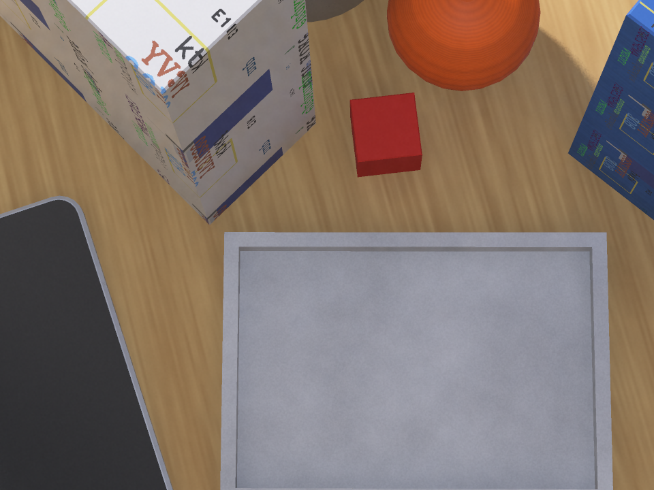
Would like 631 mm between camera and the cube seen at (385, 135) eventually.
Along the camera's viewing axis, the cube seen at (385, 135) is 758 mm out.
